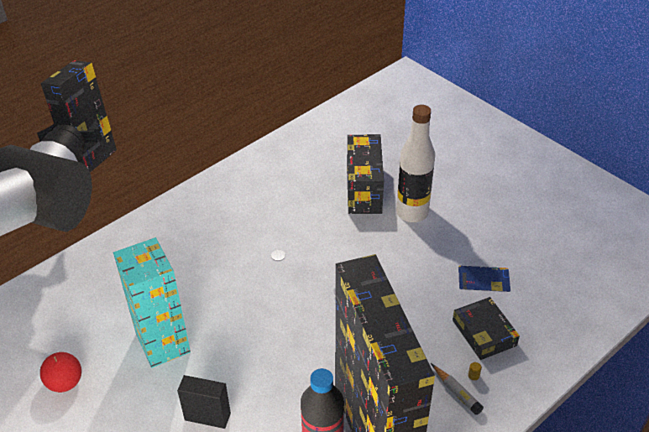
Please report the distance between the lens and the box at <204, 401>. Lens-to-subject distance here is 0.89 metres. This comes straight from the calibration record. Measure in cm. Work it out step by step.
Distance ≈ 89.0 cm (as stated)
There's nothing to calculate: the depth is 89.0 cm.
